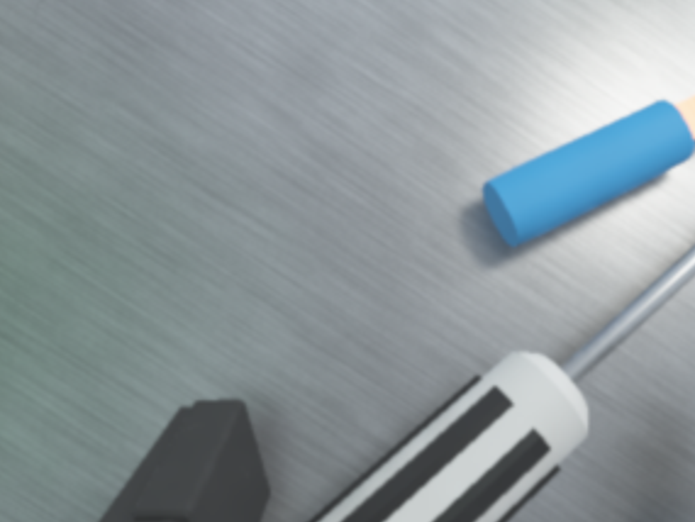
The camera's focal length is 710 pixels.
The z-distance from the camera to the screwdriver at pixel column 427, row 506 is 11 centimetres.
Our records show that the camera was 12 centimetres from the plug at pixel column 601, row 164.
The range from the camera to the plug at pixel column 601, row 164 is 12 centimetres.
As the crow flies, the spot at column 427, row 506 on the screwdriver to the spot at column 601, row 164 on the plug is 6 centimetres.
